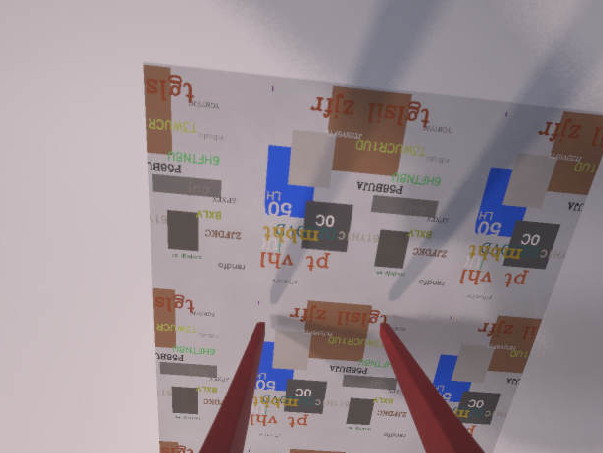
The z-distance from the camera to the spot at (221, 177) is 12.6 centimeters.
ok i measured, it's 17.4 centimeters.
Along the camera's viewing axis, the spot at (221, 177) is 17.4 centimeters out.
